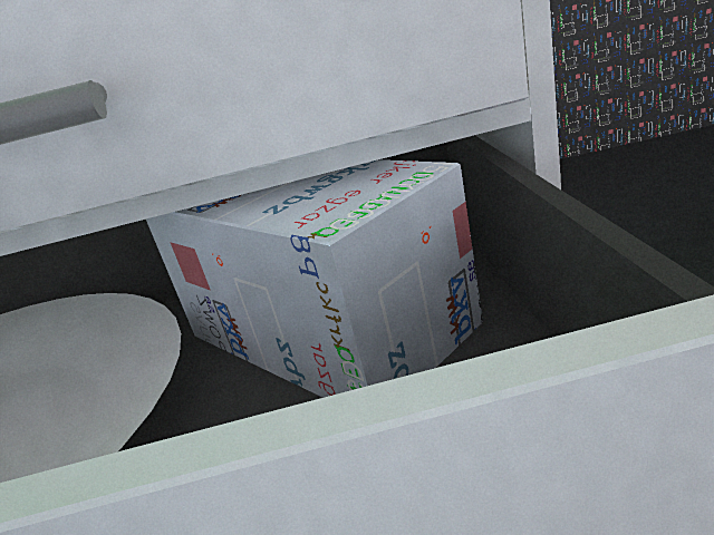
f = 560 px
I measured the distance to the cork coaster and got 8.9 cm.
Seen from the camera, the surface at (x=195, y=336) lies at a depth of 28 cm.
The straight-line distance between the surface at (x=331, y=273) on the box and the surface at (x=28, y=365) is 20 cm.
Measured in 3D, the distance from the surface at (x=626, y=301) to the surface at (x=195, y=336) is 20.3 cm.
